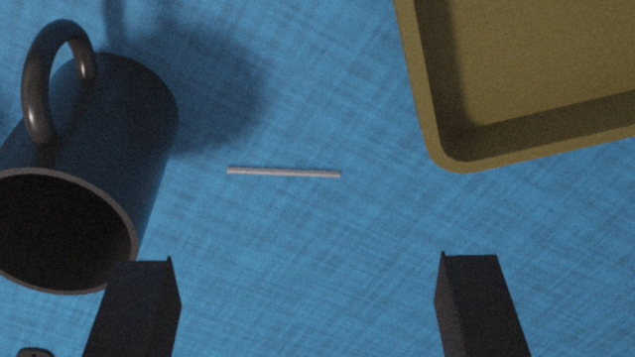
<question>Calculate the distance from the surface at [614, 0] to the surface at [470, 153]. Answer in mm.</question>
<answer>102 millimeters</answer>
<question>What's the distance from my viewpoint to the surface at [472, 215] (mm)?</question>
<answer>383 millimeters</answer>
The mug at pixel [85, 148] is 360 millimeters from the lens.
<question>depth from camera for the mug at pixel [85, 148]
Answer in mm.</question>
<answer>360 millimeters</answer>
